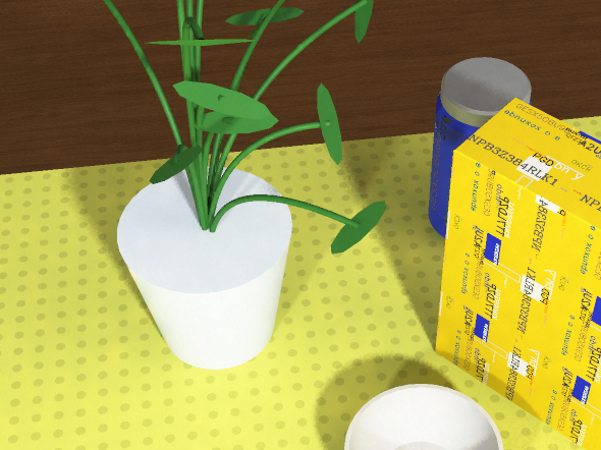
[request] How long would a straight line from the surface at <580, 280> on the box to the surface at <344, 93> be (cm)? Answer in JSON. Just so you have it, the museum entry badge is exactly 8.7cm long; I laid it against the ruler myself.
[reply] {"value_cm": 169.7}
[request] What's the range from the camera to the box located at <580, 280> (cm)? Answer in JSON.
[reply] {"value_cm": 64.7}
